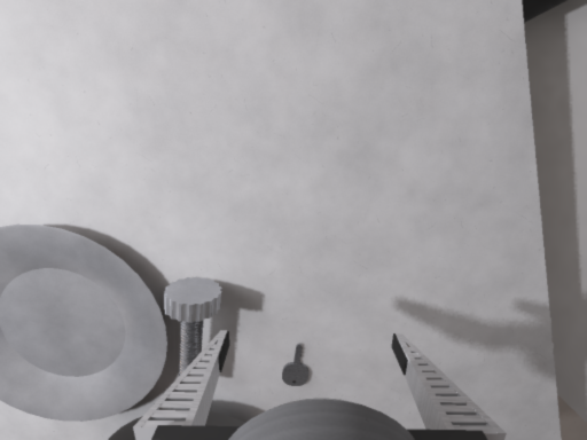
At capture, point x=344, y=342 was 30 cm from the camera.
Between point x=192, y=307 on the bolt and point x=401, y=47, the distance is 26.8 cm.
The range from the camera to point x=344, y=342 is 30 cm.
